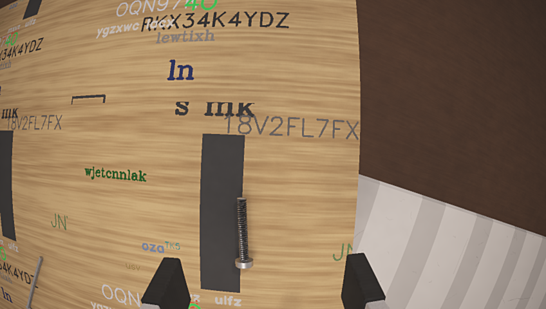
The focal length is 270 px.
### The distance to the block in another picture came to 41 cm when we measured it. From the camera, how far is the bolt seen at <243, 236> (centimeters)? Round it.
13 cm.

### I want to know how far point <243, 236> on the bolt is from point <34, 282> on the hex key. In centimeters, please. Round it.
18 cm.

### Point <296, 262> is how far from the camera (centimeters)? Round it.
14 cm.

